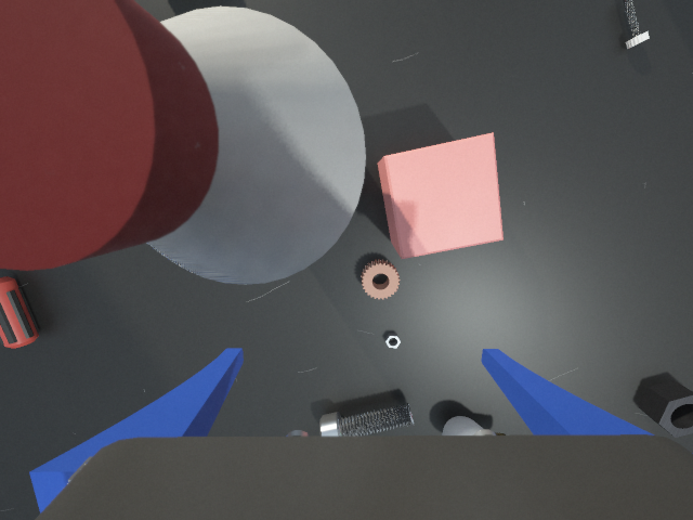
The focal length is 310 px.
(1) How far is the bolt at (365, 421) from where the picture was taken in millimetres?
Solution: ~232 mm
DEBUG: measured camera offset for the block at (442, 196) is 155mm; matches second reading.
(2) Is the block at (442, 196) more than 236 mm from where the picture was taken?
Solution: no
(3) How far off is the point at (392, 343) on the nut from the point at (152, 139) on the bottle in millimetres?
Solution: ~222 mm
